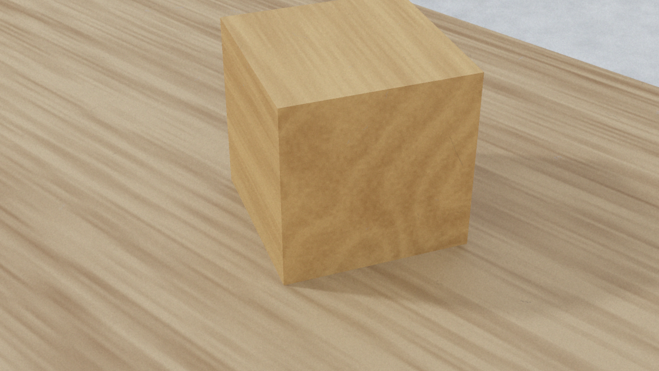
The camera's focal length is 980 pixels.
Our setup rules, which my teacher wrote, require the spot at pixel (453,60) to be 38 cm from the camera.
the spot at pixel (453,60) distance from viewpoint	27.7 cm
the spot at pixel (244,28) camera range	29.4 cm
